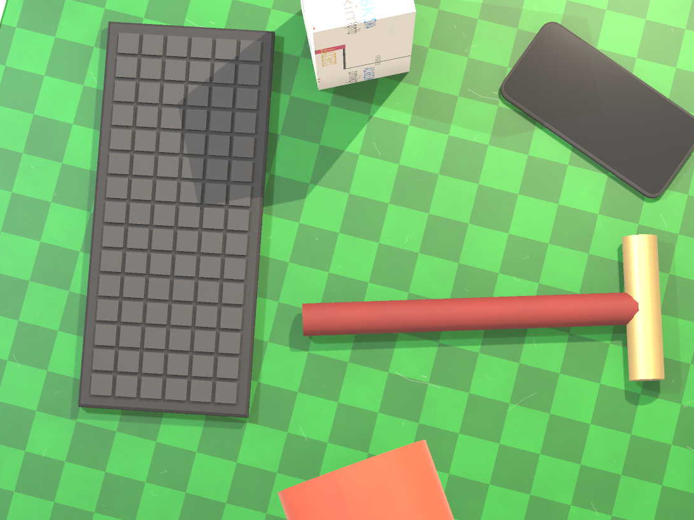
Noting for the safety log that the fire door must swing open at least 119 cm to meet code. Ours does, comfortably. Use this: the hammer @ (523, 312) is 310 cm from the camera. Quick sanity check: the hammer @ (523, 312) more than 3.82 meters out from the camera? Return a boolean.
False
